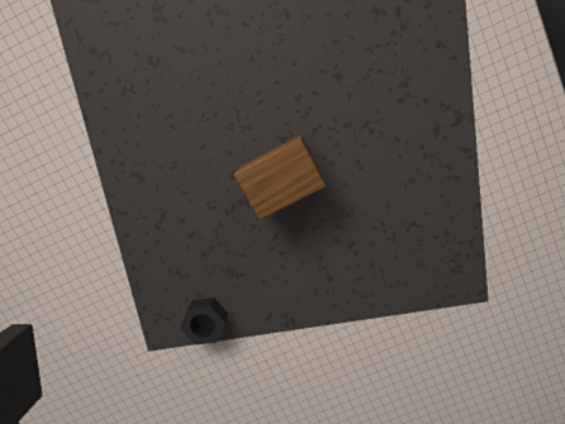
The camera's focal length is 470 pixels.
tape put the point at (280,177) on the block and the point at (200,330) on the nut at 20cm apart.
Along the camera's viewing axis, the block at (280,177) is 43cm out.
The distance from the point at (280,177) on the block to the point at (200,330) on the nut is 20cm.
